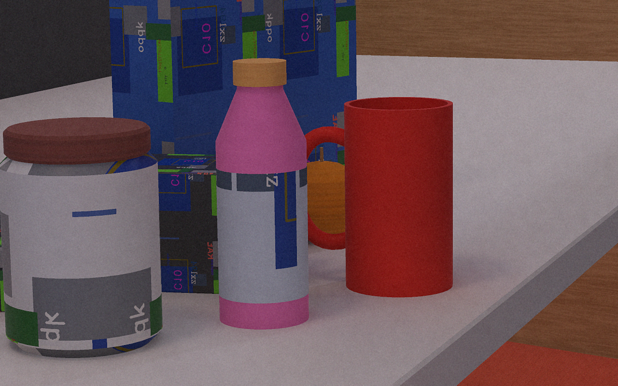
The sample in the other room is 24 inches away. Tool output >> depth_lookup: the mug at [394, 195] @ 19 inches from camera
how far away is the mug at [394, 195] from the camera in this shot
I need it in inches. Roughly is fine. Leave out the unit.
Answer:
19
